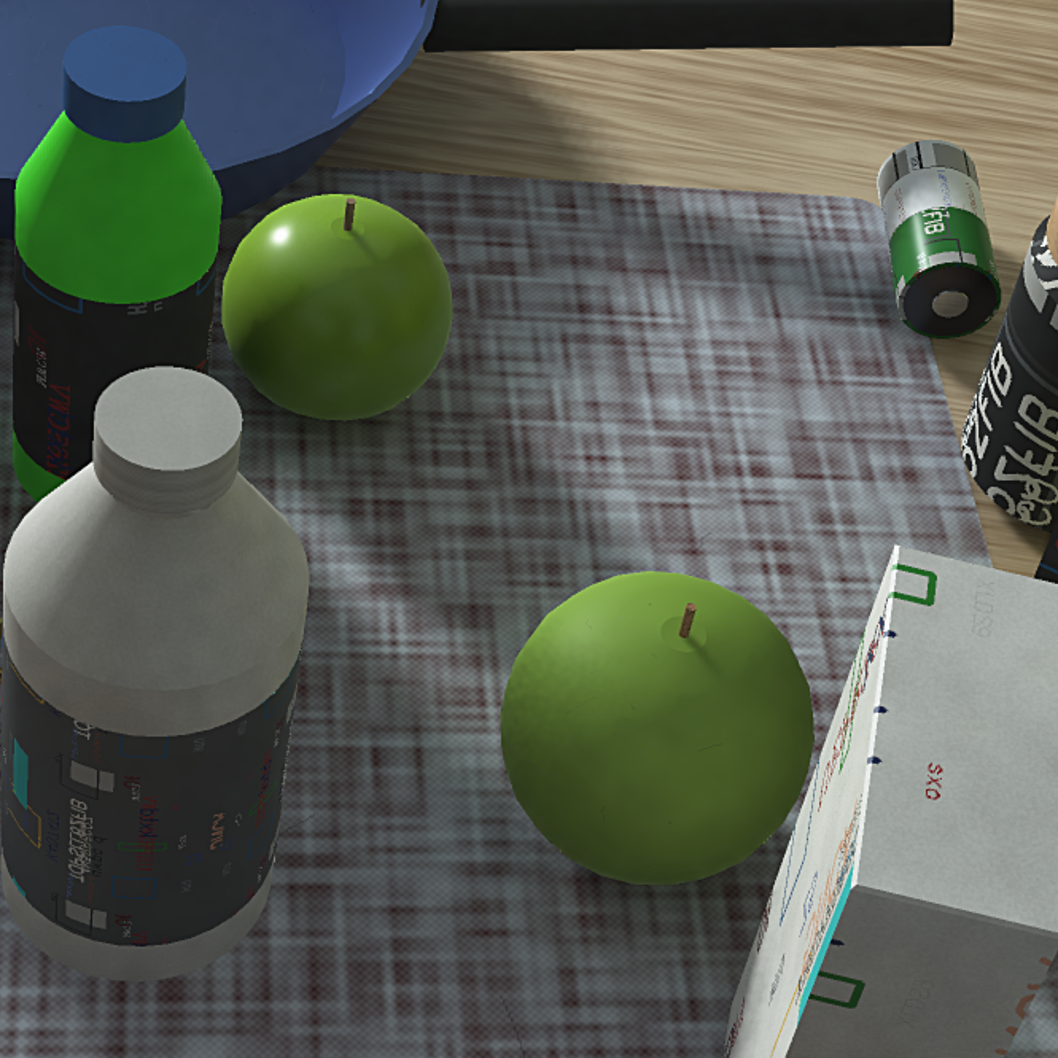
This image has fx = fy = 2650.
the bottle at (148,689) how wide 0.063 m
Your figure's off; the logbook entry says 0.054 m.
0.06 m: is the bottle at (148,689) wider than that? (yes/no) No
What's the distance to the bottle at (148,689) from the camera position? 0.474 m
